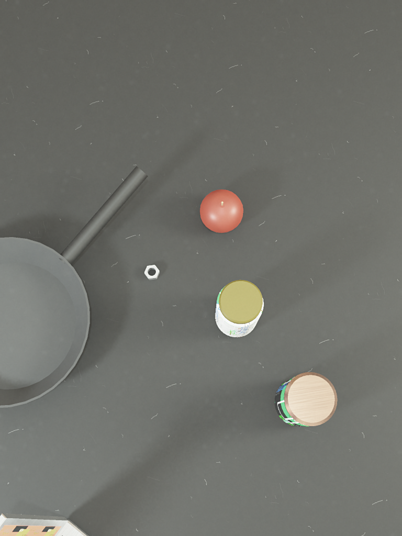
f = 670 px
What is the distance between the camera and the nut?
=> approx. 0.982 meters
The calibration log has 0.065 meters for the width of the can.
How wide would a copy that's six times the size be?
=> 0.39 meters
